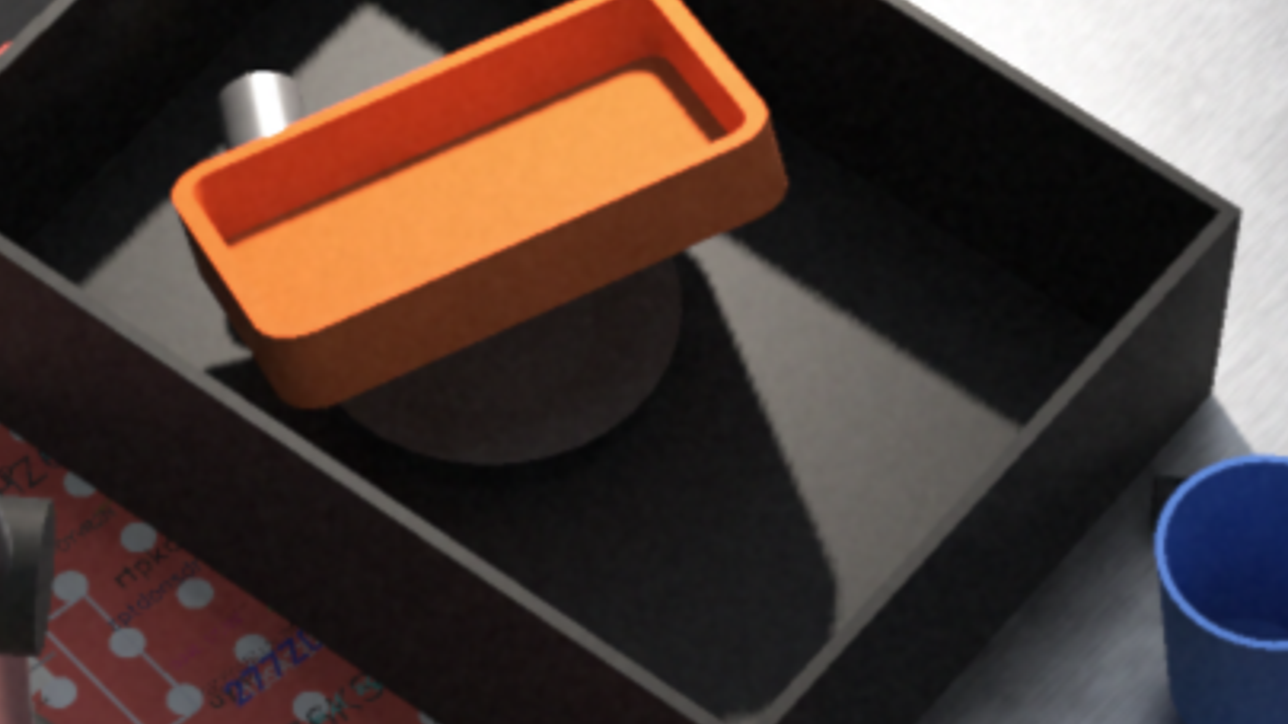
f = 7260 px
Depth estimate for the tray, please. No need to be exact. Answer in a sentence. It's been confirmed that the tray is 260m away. About 2.7m, going by the photo. Is 260m a typo?
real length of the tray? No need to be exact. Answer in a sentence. It comes to about 0.2m.
